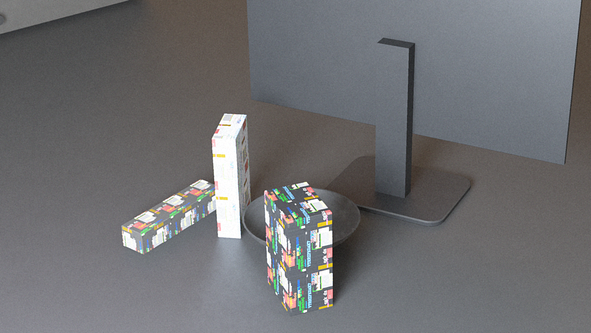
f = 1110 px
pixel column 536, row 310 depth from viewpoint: 1.6 metres
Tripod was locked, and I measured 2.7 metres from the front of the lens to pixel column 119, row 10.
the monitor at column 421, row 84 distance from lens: 1.8 metres
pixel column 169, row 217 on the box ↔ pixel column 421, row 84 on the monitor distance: 0.5 metres
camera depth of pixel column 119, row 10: 2.7 metres
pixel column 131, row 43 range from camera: 2.5 metres
